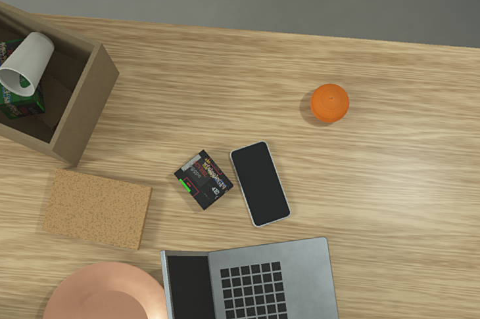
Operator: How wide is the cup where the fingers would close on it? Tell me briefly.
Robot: Looks like 60 mm.
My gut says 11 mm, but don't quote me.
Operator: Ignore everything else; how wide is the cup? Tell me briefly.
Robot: About 60 mm.
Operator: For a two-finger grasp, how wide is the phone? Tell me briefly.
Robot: My estimate is 73 mm.
